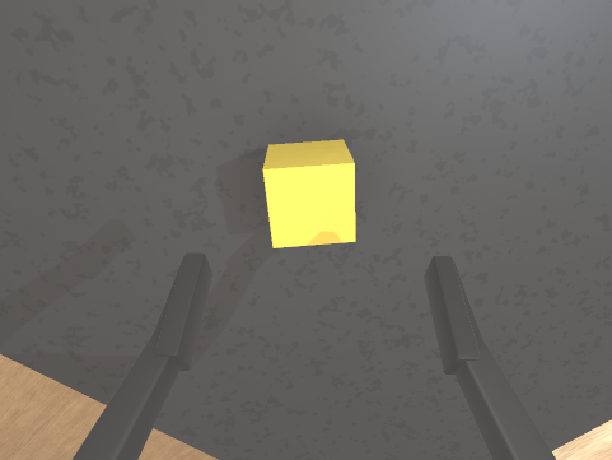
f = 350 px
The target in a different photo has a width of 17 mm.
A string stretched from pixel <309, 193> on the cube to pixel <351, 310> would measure 118 mm.
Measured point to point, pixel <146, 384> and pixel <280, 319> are 156 mm apart.
